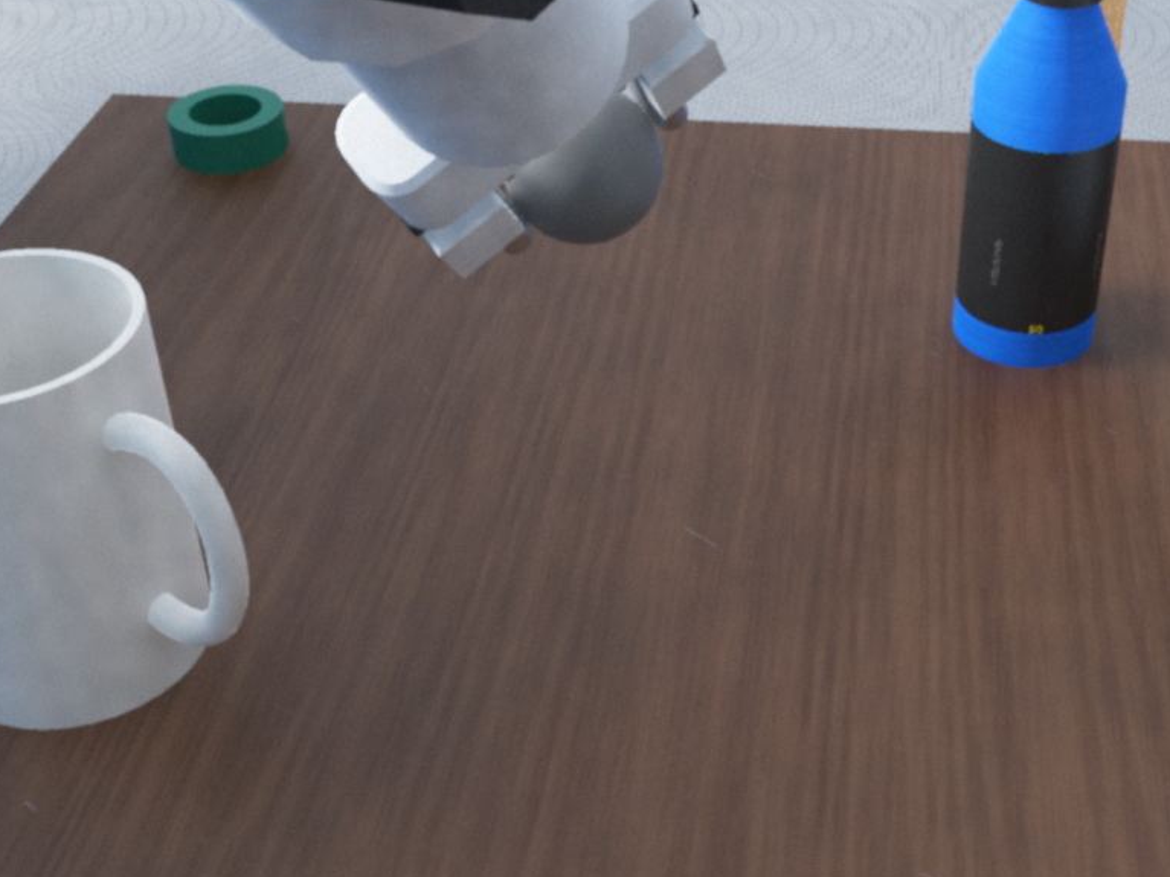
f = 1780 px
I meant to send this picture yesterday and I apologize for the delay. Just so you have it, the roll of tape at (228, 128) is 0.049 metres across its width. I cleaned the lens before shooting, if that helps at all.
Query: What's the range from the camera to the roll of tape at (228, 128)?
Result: 0.778 metres
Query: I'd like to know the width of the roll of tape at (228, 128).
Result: 0.049 metres
